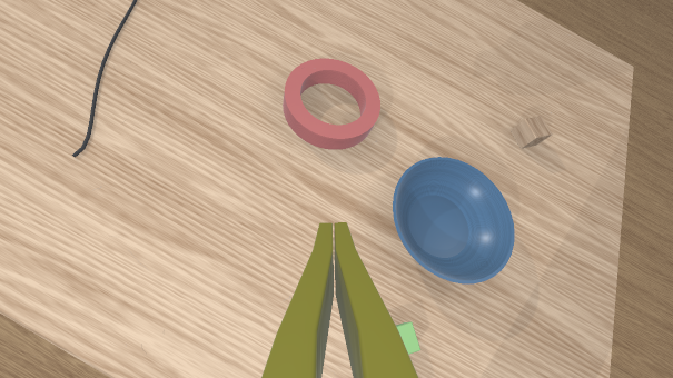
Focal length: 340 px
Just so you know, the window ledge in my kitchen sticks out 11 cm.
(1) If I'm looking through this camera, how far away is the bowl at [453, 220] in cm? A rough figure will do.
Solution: Approximately 37 cm.
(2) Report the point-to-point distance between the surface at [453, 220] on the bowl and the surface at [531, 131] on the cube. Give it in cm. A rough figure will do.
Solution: Approximately 17 cm.
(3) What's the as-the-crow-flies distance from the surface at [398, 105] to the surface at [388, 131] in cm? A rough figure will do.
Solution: Approximately 5 cm.
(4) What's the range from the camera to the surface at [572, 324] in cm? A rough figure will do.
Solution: Approximately 36 cm.
